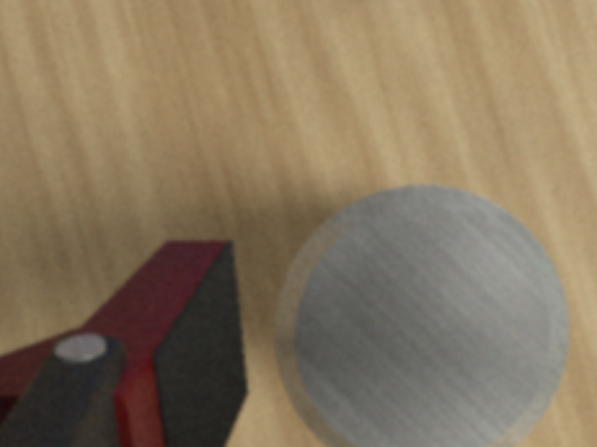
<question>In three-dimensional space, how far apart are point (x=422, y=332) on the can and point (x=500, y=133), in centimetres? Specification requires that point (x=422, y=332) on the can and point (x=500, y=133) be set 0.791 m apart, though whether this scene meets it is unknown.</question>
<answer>14.4 centimetres.</answer>
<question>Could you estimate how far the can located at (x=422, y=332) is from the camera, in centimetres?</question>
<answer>17.3 centimetres.</answer>
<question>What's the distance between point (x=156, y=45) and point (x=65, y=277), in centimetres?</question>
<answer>7.6 centimetres.</answer>
